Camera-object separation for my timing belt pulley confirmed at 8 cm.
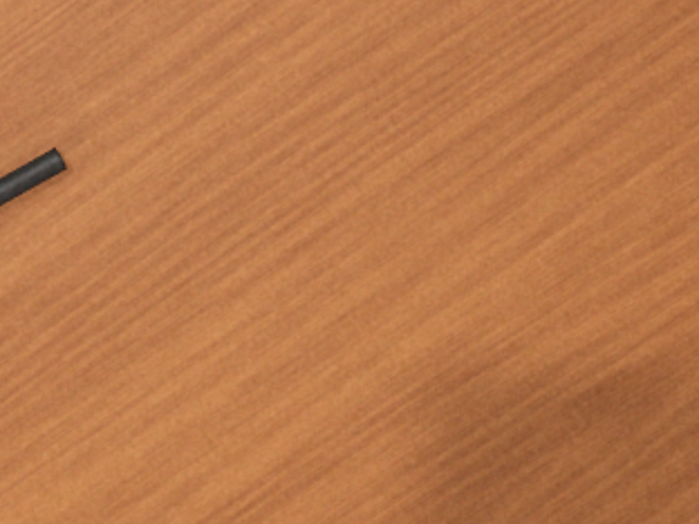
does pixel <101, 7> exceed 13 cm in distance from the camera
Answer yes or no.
yes
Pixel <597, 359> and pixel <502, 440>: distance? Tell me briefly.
About 2 cm apart.
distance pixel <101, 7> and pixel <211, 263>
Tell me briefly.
Roughly 4 cm in a straight line.
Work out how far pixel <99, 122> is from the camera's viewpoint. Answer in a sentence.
The depth is 16 cm.
